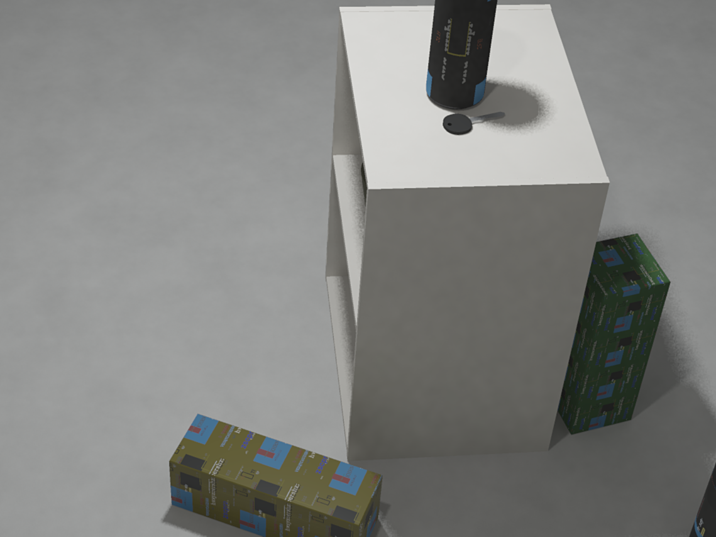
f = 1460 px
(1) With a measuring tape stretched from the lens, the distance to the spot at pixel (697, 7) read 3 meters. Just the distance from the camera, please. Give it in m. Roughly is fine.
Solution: 3 meters
